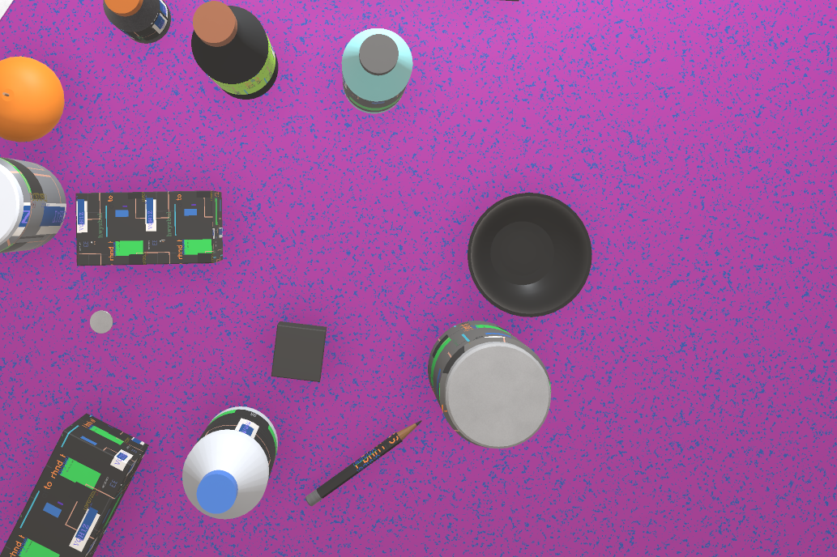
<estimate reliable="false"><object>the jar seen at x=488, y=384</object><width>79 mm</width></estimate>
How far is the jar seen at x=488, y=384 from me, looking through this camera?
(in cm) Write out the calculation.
Real size ≈ 8.5 cm
Edge pixels: (449, 423), (526, 346)
Apparent size = √((526 - 449)² + (423 - 346)²) = 109 px
Focal length ≈ 1070 px
Distance = focal length · real size / apparent size = 1070 · 8.5 / 109 = 83.4 cm
